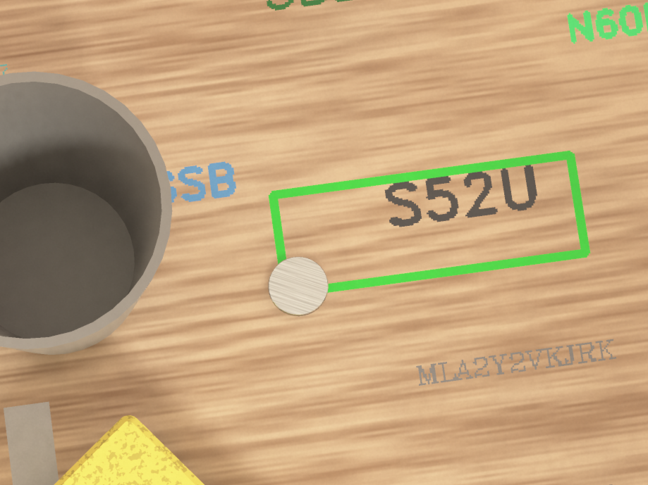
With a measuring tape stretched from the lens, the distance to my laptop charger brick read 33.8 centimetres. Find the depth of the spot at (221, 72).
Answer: 98.9 centimetres
